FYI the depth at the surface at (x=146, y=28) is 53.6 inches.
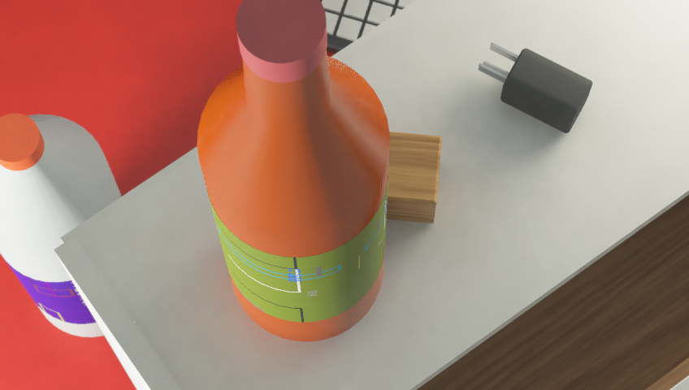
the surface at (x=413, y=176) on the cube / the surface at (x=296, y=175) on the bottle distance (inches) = 7.8
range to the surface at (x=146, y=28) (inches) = 53.6
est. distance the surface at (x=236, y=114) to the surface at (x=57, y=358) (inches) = 26.6
